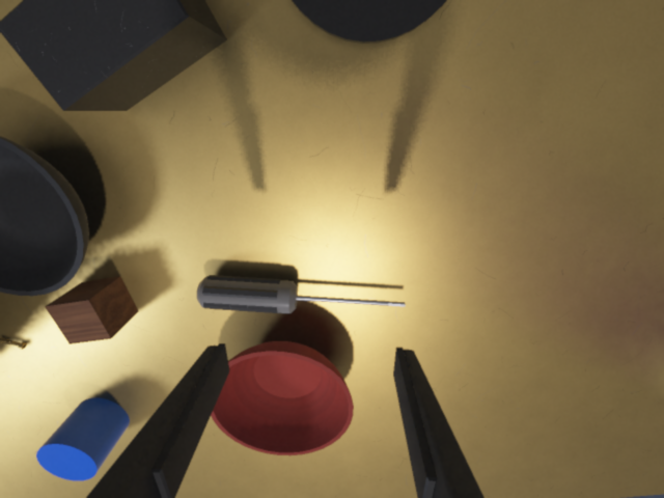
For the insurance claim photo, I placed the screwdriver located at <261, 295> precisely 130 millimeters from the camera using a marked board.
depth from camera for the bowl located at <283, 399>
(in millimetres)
about 170 millimeters
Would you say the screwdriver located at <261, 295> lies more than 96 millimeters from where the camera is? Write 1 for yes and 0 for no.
1
